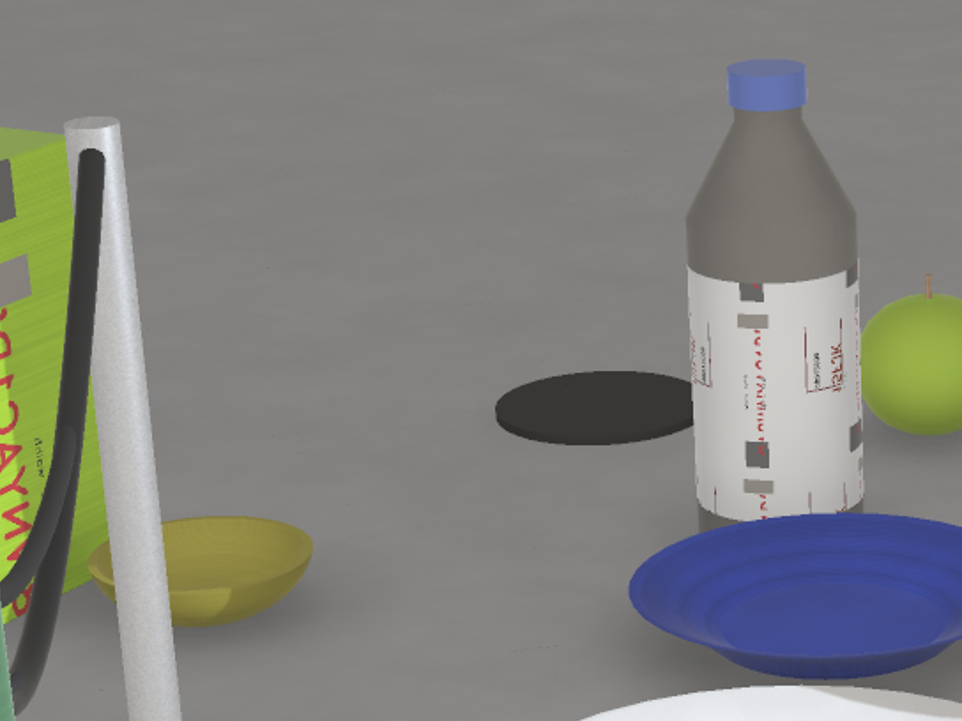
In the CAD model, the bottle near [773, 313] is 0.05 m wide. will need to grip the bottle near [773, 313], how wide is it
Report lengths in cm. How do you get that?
True span ≈ 5.0 cm (your figure)
So the width is 5.0 cm.
